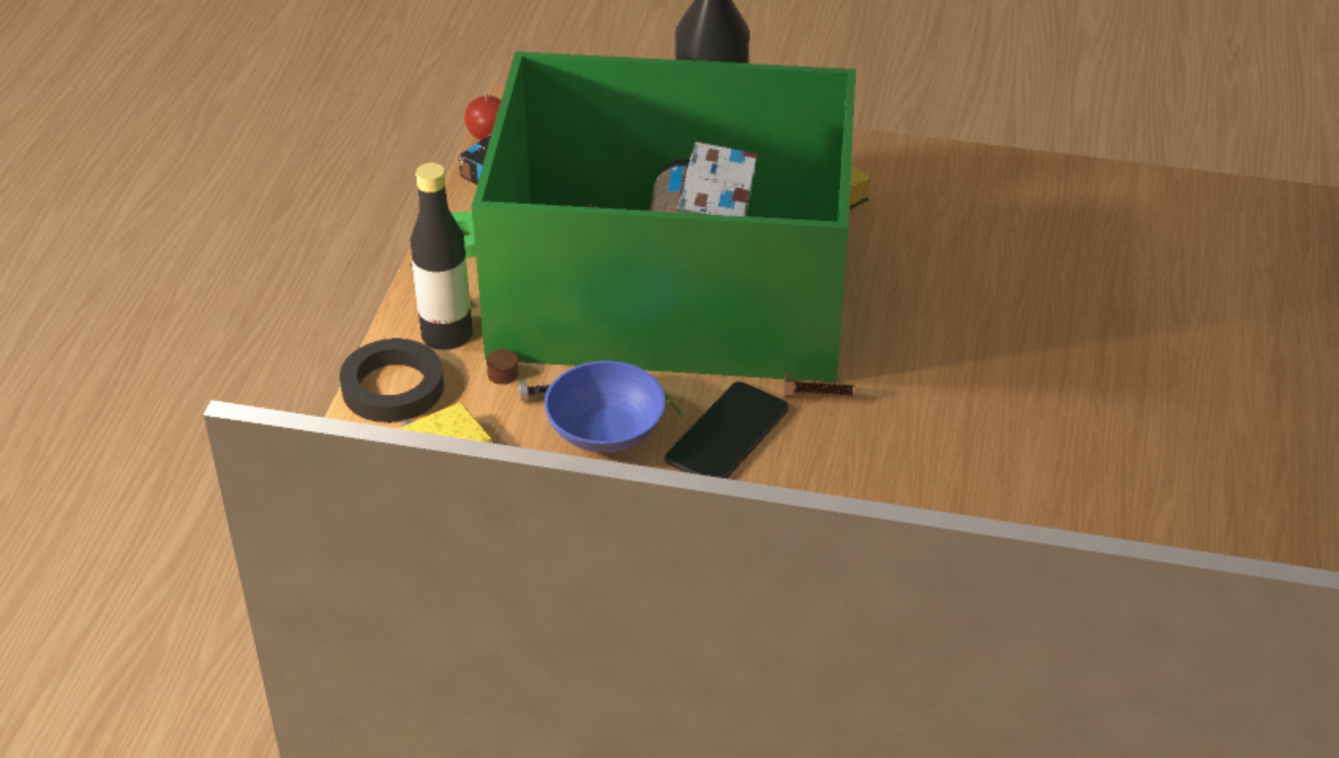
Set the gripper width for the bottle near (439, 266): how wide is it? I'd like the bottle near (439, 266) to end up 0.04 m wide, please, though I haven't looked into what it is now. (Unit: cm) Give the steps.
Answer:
Depth ≈ 216.9 cm
Opposite edges: (413, 259), (465, 253)
Size in the image = √((465 - 413)² + (259 - 253)²) = 52 px
Focal length ≈ 1960 px
Actual size = depth · size in the image / focal length = 216.9 · 52 / 1960 = 5.8 cm
